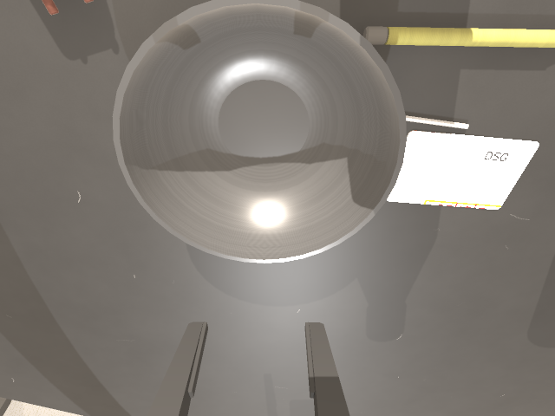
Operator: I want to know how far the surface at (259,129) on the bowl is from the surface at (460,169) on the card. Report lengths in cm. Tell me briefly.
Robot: About 13.7 cm apart.
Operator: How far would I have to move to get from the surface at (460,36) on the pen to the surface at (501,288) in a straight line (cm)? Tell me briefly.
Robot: Straight line: 23.1 cm.
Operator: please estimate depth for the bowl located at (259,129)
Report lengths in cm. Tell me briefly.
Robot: Looks like 19.8 cm.
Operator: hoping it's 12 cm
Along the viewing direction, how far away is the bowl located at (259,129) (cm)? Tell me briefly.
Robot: Approximately 19.8 cm.
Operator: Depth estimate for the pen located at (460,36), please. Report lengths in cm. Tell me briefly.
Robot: About 16.4 cm.
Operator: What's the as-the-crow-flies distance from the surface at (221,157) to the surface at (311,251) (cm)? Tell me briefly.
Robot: They're about 8.3 cm apart.
